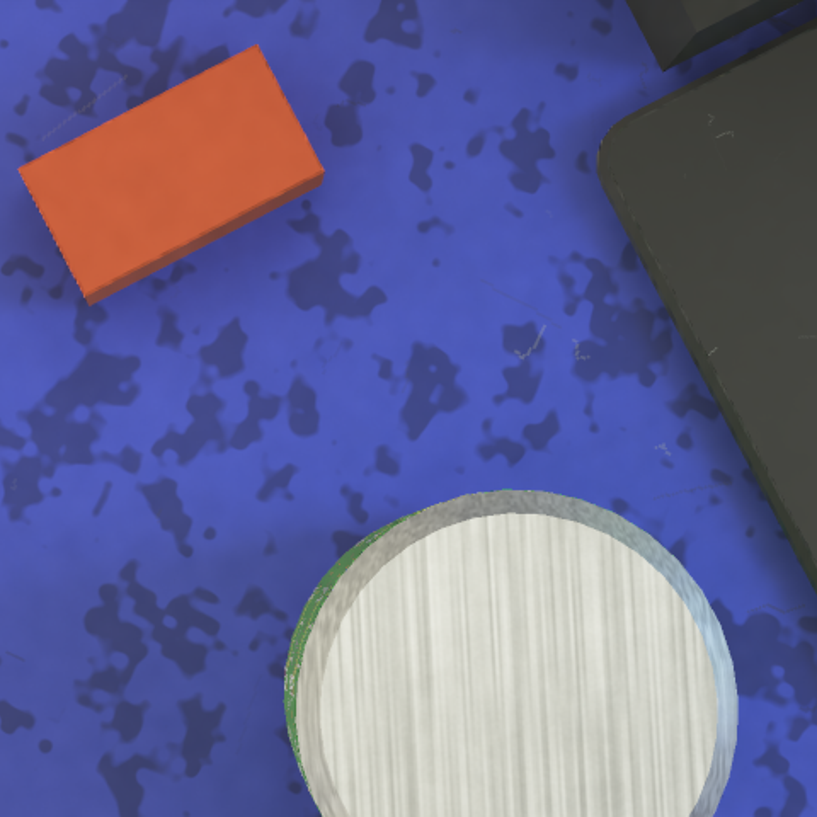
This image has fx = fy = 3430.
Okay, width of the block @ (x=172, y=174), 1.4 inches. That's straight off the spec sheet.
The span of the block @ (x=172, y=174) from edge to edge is 1.4 inches.
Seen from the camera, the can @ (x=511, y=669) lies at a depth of 26.7 inches.
